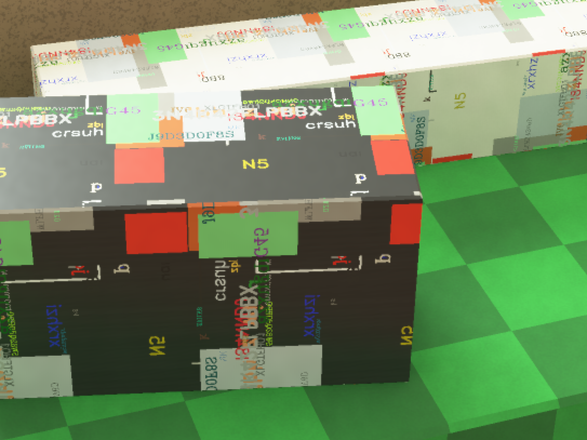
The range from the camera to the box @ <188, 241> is 461 mm.
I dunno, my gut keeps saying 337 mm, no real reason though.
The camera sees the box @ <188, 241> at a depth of 461 mm.
